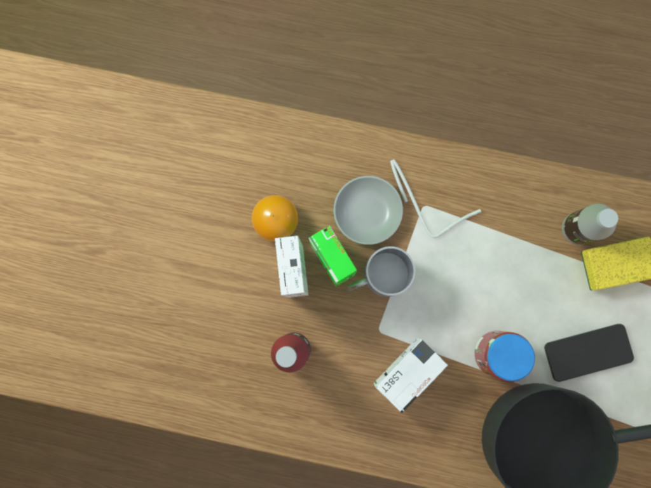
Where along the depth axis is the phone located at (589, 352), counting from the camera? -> 1.37 m.
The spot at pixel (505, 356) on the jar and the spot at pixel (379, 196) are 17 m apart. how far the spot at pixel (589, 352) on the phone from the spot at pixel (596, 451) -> 0.17 m.
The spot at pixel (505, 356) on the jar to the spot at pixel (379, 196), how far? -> 17 m can't be right. It looks like about 0.36 m.
